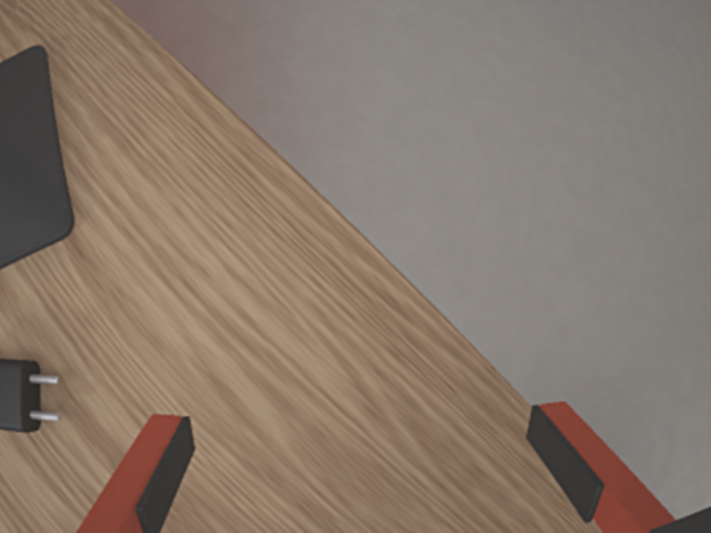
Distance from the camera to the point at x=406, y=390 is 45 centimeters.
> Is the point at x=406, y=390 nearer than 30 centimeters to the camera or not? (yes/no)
No
